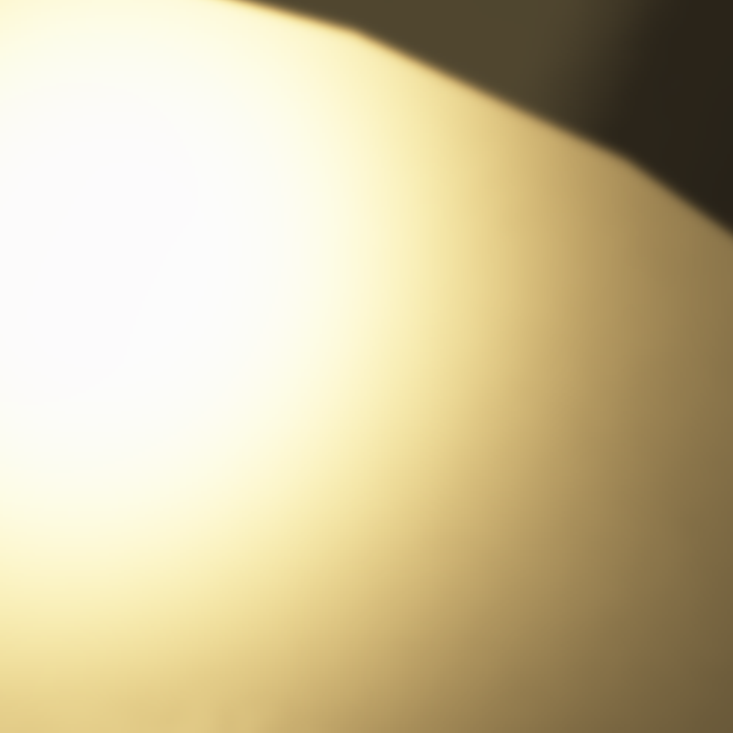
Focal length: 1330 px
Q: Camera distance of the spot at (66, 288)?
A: about 2.8cm
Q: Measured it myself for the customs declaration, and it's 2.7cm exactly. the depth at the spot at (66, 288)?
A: 2.7cm
